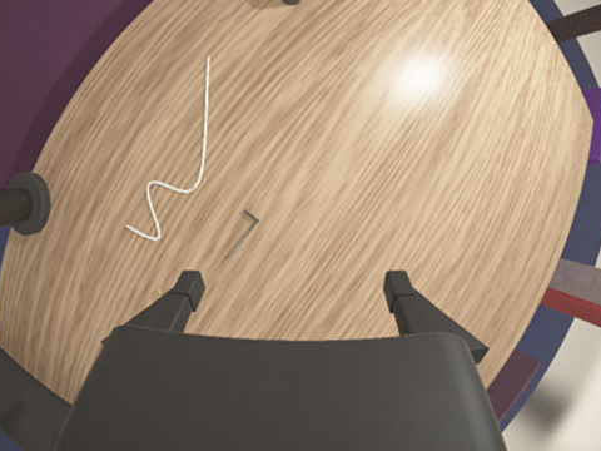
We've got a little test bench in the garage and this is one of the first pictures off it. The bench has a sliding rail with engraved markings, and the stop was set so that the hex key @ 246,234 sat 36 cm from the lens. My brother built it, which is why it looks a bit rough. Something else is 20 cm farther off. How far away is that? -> It works out to 56 cm.
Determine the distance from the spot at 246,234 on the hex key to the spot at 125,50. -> It comes to 32.3 cm.
